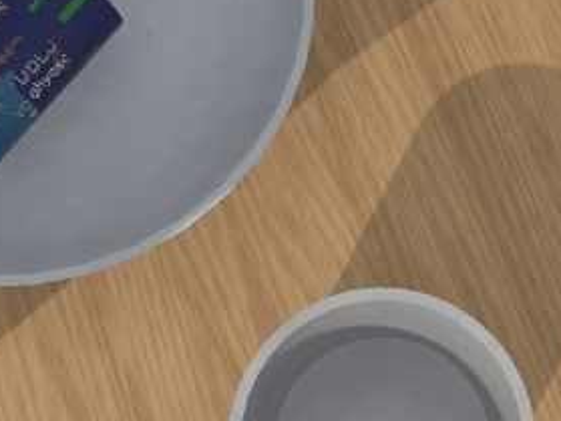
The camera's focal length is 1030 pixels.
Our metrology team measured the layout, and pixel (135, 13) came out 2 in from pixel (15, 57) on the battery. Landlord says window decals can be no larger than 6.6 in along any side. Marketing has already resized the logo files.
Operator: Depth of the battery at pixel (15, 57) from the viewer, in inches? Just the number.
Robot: 12.5
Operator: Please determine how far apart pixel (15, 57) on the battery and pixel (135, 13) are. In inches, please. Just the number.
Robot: 2
